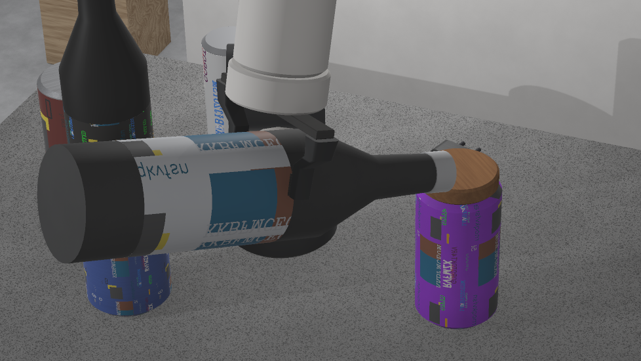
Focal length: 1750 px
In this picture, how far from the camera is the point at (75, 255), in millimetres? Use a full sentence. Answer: The point at (75, 255) has a depth from the camera of 1099 millimetres.
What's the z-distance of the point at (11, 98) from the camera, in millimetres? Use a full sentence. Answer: The point at (11, 98) has a depth from the camera of 3096 millimetres.
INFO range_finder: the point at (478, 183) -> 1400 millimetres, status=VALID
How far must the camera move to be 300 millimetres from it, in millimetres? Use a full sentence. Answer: Going by the figure you gave, it's 1100 millimetres.
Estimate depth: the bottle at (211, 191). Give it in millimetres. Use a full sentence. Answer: The distance from the camera to the bottle at (211, 191) is 1110 millimetres.
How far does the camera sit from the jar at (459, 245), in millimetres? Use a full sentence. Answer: Along the camera's viewing axis, the jar at (459, 245) is 1418 millimetres out.
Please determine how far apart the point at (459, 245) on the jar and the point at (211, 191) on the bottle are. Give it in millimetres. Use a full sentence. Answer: The direct distance between the point at (459, 245) on the jar and the point at (211, 191) on the bottle works out to 361 millimetres.
